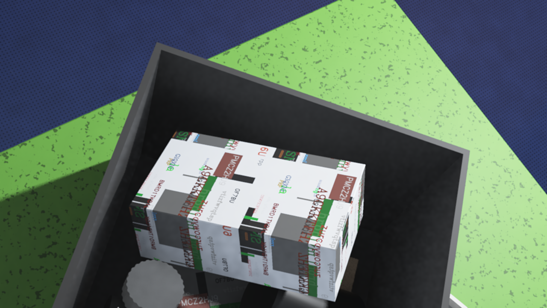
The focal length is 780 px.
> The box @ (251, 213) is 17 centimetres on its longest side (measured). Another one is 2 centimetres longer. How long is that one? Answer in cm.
19
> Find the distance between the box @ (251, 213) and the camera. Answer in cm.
56.8
